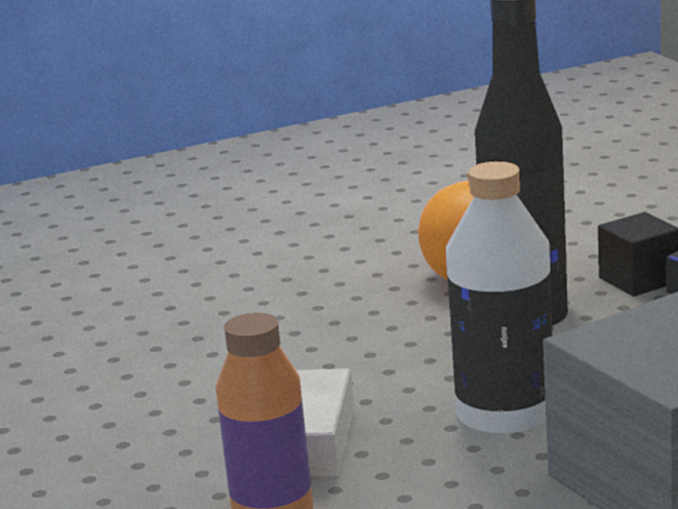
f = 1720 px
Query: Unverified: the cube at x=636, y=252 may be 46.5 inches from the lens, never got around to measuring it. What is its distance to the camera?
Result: 47.9 inches
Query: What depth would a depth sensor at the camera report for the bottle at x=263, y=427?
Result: 37.5 inches
